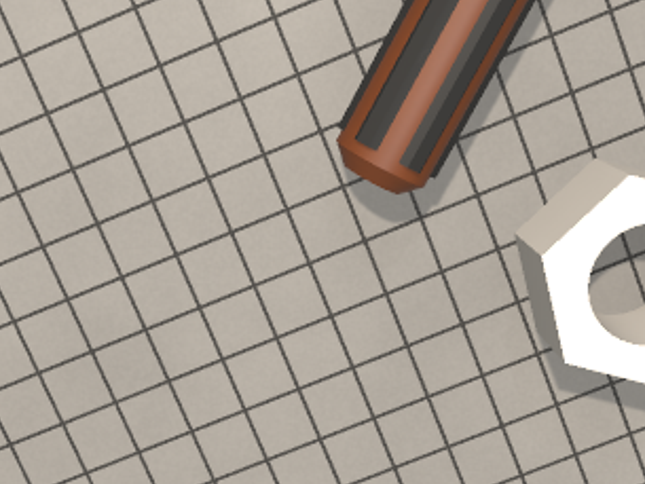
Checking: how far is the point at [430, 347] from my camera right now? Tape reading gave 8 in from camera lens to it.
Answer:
8 in
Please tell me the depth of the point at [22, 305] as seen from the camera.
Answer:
7.7 in
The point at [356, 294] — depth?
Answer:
7.9 in
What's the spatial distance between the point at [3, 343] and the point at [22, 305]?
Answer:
0.3 in
